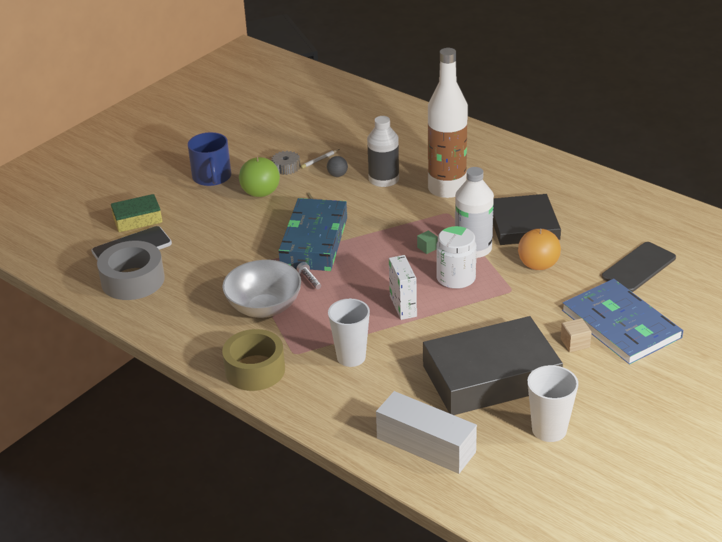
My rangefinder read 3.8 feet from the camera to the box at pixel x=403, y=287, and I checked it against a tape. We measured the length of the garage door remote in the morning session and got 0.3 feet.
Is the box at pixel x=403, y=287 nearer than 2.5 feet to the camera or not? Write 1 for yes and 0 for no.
0

